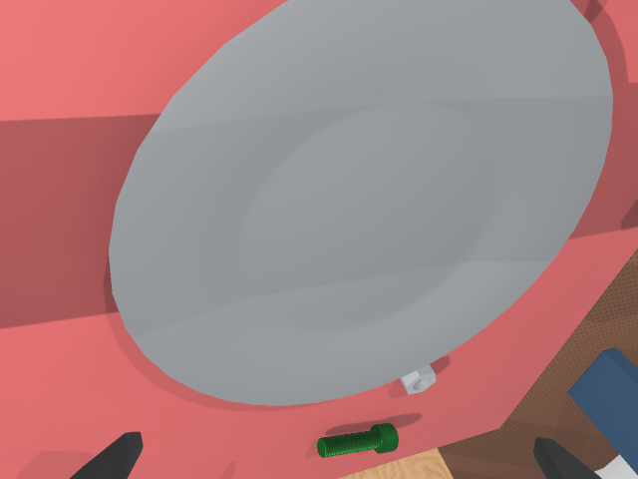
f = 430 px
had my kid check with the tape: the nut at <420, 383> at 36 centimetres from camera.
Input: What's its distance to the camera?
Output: 36 centimetres.
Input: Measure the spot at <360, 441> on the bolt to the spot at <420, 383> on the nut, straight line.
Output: 8 centimetres.
